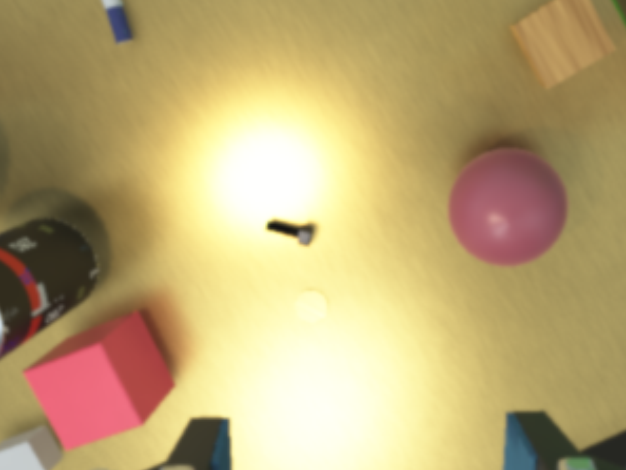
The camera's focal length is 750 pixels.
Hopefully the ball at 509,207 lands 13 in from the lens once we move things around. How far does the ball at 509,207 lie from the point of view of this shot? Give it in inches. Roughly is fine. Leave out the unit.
15

